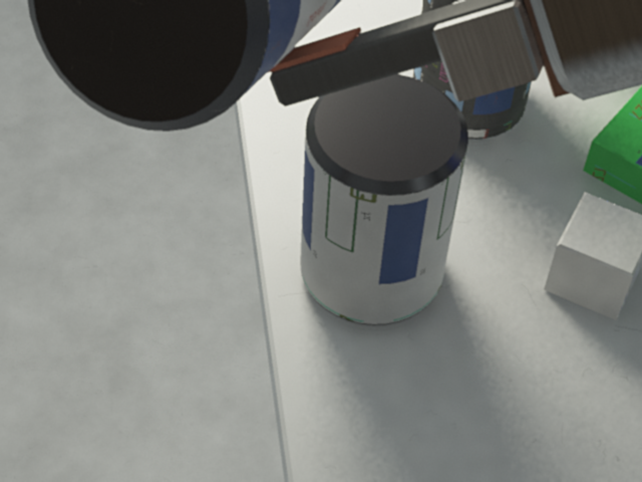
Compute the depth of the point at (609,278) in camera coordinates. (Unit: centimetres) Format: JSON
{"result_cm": 63.4}

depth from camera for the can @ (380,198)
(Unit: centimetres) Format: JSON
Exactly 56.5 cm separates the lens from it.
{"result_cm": 56.5}

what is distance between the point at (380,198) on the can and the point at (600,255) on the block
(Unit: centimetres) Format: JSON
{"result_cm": 13}

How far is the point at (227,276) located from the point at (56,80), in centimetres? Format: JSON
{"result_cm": 39.2}

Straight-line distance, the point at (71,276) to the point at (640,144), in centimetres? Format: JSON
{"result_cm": 93.9}

